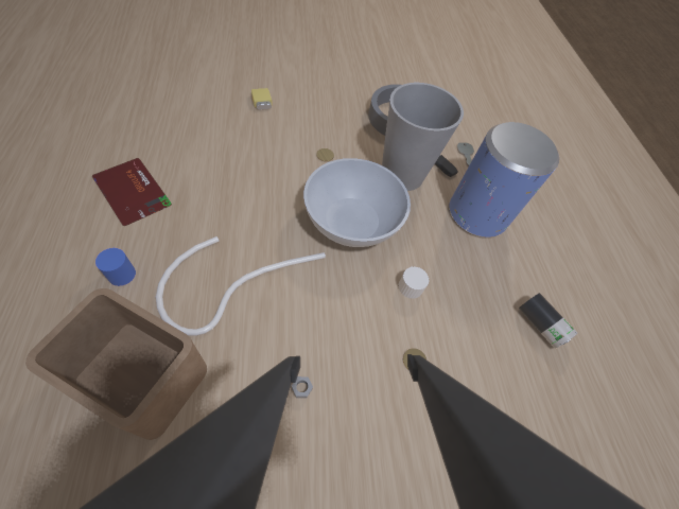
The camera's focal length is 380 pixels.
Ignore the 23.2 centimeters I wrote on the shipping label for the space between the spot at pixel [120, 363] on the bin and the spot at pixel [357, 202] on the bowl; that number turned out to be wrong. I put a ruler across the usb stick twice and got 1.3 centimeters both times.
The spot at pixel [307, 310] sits 37.4 centimeters from the camera.
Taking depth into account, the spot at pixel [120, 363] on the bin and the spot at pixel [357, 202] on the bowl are 28.6 centimeters apart.
